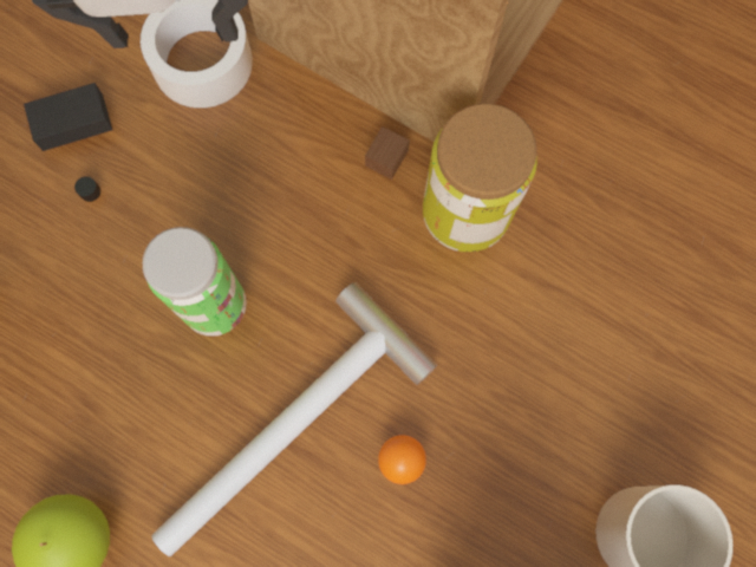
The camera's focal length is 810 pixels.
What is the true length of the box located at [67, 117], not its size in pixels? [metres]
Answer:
Around 0.075 meters long.
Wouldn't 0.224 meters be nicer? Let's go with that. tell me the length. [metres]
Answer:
0.075 meters.
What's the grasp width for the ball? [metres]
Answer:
Looks like 0.042 meters.
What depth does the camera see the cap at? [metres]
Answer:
I'd estimate 0.798 meters.
